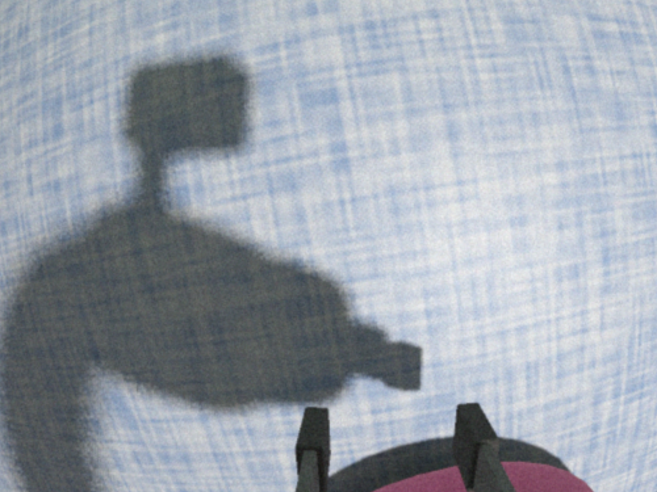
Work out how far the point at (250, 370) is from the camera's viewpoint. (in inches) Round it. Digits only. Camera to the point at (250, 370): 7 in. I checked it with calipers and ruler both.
7

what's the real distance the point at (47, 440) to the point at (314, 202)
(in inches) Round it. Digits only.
9

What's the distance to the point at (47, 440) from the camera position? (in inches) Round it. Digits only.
8

